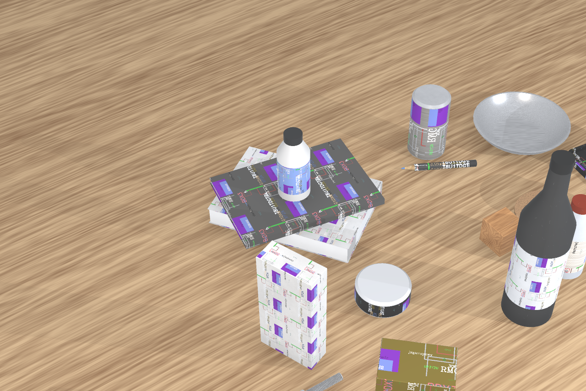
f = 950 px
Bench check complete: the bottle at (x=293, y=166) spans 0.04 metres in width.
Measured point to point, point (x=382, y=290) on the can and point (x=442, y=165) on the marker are 0.25 metres apart.
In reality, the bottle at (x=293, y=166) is 0.04 metres wide.
